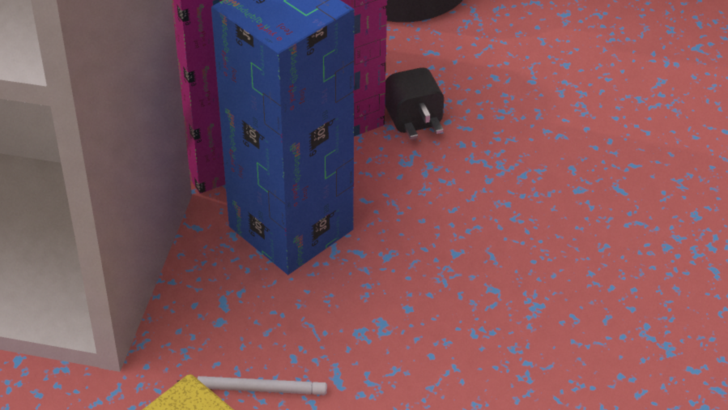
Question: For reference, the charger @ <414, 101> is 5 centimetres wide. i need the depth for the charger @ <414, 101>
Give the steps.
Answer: Real size ~ 5.0 cm (given)
Endpoints: (387, 109), (443, 97)
Size in the image = sqrt((443 - 387)**2 + (109 - 97)**2) = 57 px
Focal length ~ 1430 px
Depth = focal length * real size / size in the image = 1430 * 5.0 / 57 = 125.4 cm
